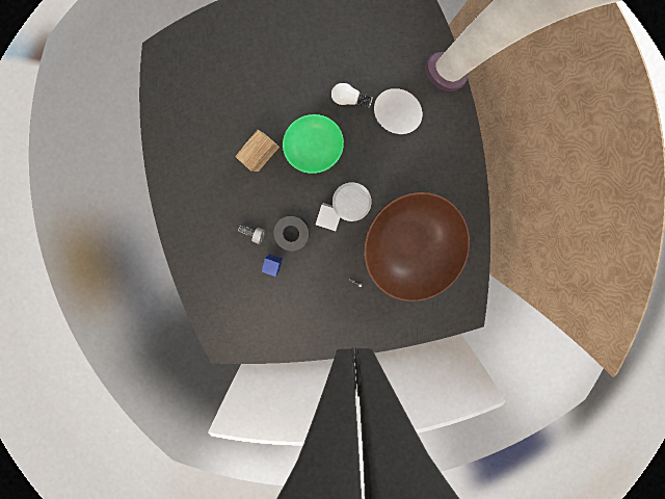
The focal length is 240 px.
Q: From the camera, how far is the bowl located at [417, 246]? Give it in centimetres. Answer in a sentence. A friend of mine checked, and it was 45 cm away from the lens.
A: It's 45 cm.
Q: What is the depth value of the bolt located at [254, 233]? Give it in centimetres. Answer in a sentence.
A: That's 42.8 cm.
